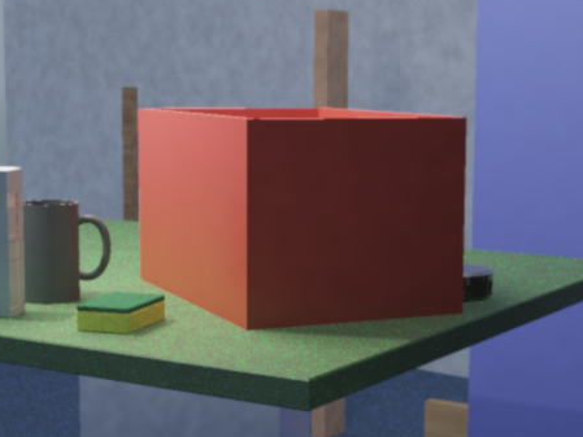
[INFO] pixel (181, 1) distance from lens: 5.73 m.
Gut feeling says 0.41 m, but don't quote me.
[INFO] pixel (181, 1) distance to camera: 5.73 m.
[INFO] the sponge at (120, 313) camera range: 1.36 m.
